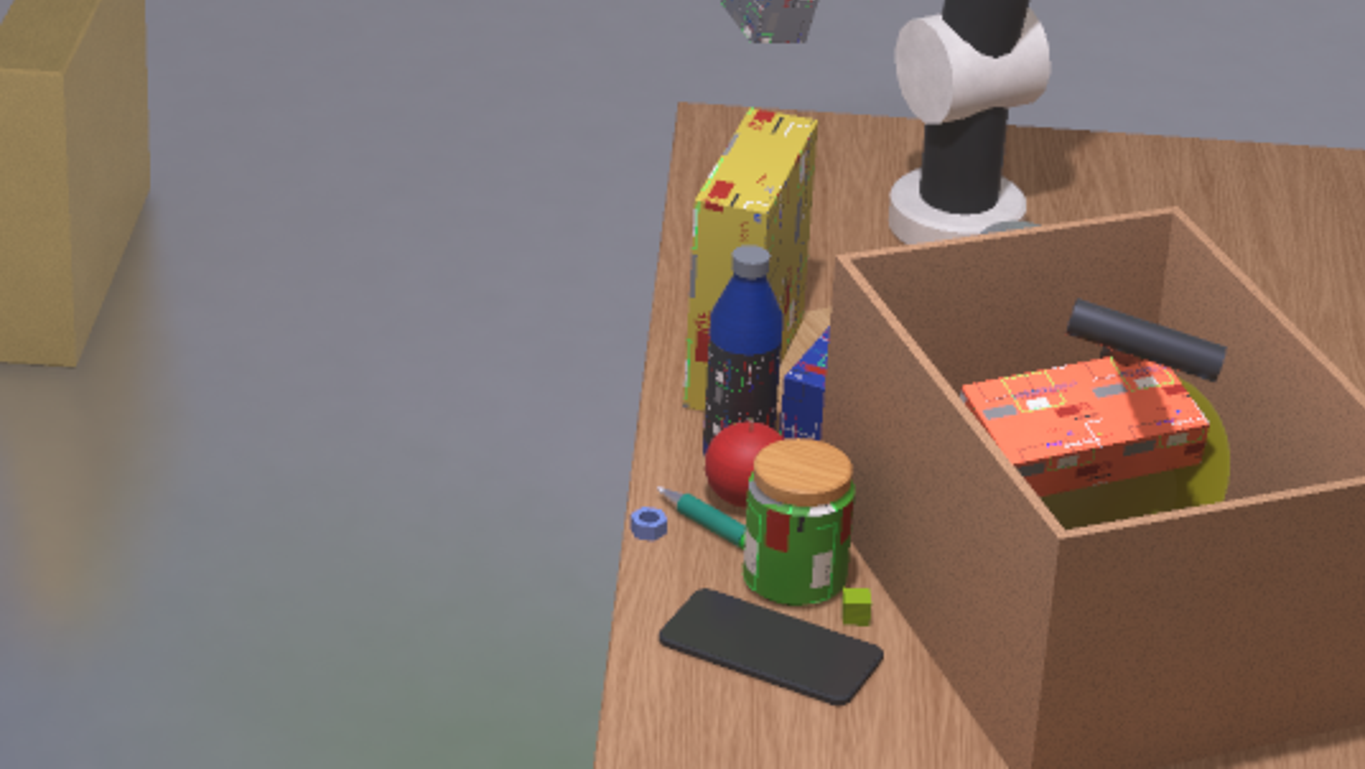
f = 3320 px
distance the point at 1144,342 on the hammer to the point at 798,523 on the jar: 0.33 m
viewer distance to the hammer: 2.32 m
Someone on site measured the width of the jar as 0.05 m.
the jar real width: 0.05 m
